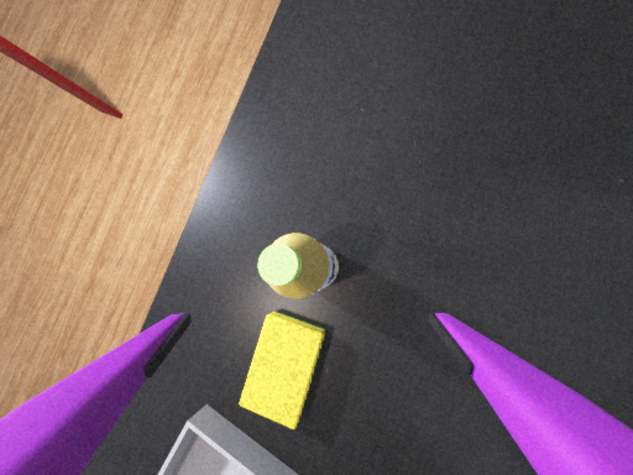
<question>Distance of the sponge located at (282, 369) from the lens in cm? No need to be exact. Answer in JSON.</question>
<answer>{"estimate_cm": 32}</answer>
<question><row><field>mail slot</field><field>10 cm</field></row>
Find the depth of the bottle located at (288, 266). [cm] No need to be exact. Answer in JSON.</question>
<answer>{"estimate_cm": 19}</answer>
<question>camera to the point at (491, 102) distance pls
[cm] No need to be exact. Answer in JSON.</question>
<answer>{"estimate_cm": 34}</answer>
